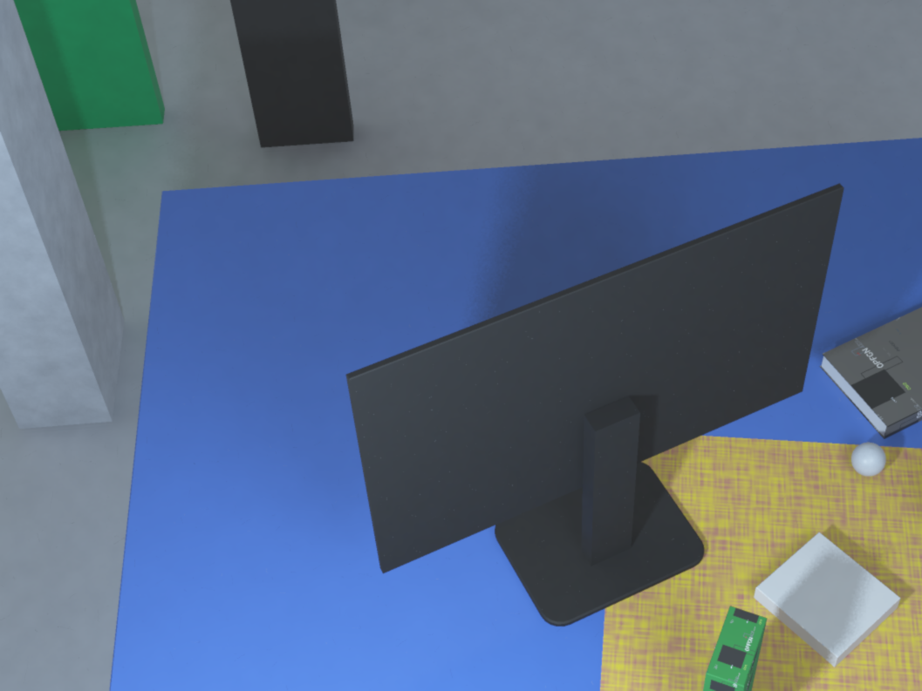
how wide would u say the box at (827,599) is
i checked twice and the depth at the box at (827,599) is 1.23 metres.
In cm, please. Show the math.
Distance from the camera = 123.0 cm (your figure)
Edge pixels: (785, 562), (868, 633)
Span in pixels = √((868 - 785)² + (633 - 562)²) = 109 px
Focal length ≈ 1460 px
Actual span = distance from the camera × span in pixels / focal length = 123.0 × 109 / 1460 = 9.2 cm
